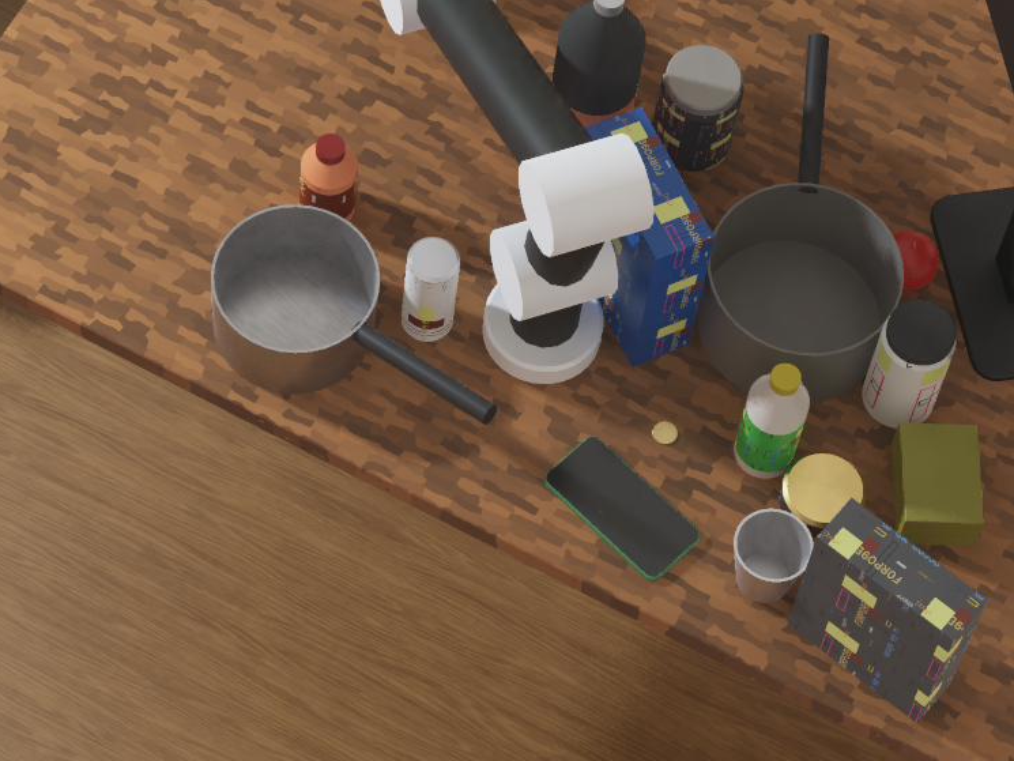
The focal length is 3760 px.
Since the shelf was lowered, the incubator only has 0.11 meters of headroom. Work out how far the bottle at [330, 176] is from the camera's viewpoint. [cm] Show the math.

Real size: about 5.7 cm
Endpoints: (301, 174), (357, 178)
Size in pixels = sqrt((357 - 301)^2 + (178 - 174)^2) = 56 px
Depth = focal length * real size / size in pixels = 3760 * 5.7 / 56 = 382.7 cm
